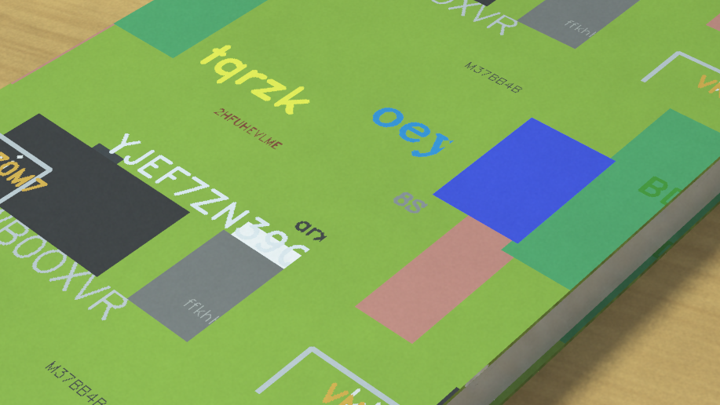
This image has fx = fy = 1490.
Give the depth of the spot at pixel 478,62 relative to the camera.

349 millimeters.

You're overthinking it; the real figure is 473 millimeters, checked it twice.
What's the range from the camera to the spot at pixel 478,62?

473 millimeters.

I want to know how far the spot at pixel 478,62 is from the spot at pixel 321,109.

54 millimeters.

